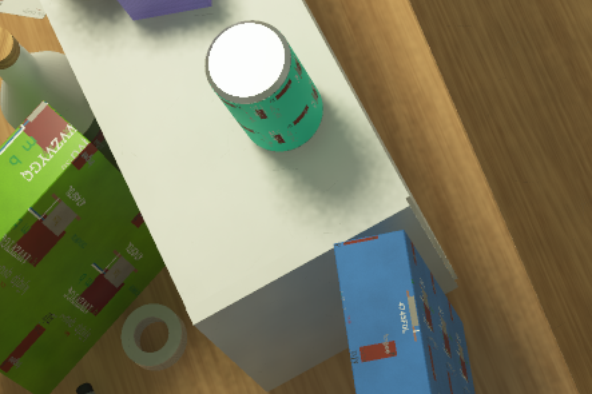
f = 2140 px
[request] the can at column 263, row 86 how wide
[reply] Approximately 0.06 m
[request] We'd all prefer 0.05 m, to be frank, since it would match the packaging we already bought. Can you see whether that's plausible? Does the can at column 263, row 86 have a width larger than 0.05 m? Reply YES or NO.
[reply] YES
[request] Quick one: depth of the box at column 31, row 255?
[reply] Approximately 1.72 m
